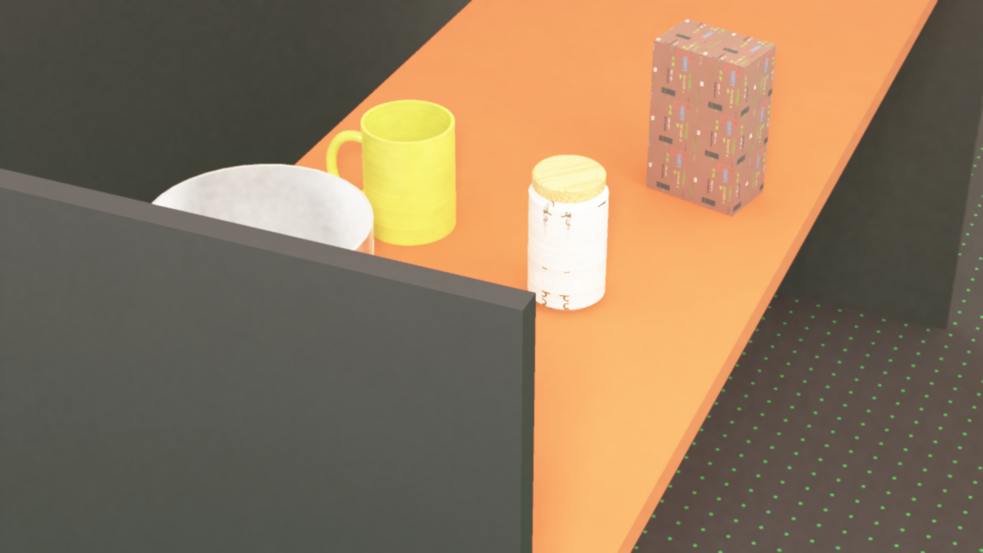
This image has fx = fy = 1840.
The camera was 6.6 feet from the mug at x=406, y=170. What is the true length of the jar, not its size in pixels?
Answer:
0.5 feet
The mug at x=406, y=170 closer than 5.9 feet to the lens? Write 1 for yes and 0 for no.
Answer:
0
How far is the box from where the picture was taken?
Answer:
6.8 feet
